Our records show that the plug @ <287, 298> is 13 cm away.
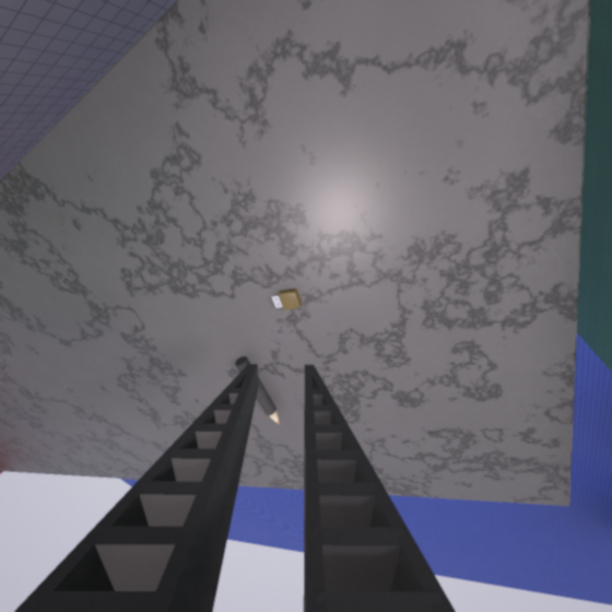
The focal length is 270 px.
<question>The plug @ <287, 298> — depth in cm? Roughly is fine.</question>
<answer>13</answer>
